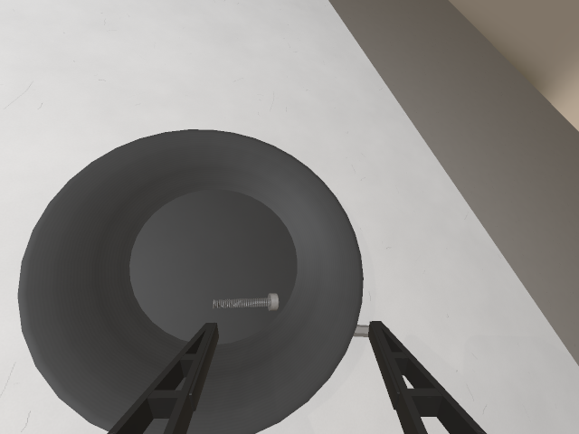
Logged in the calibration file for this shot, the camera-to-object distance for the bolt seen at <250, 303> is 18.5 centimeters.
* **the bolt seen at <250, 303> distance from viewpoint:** 18.5 centimeters
